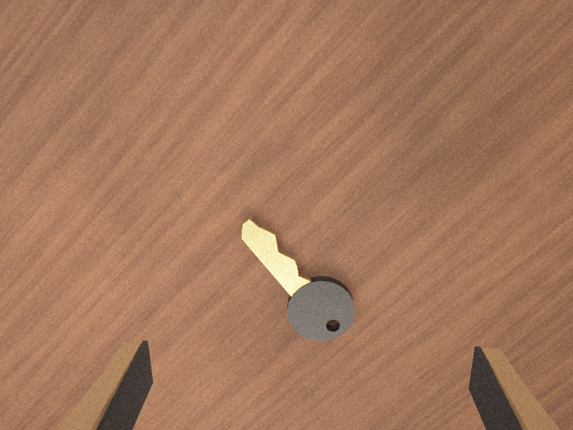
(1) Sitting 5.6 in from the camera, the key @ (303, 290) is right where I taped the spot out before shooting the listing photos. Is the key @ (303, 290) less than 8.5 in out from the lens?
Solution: Yes.
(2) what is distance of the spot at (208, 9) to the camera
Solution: 4.8 in.
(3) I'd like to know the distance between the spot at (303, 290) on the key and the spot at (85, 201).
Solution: 2.5 in.
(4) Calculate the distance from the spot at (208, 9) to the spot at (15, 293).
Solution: 3.8 in.
